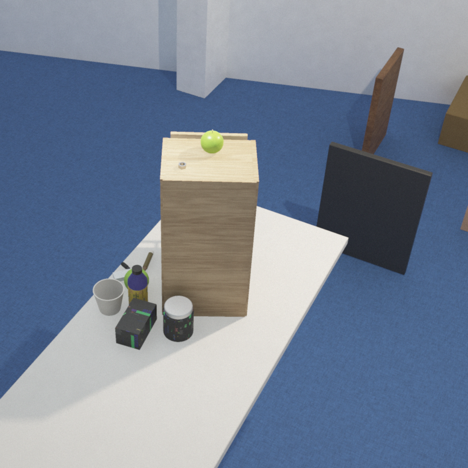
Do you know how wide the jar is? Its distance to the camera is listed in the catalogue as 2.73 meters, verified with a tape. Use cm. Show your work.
Distance = 273.0 cm (given)
Opposite edges: (163, 318), (193, 318)
Apparent size = 193 - 163 = 30 px
Focal length ≈ 780 px
True size = distance × apparent size / focal length = 273.0 × 30 / 780 = 10.5 cm
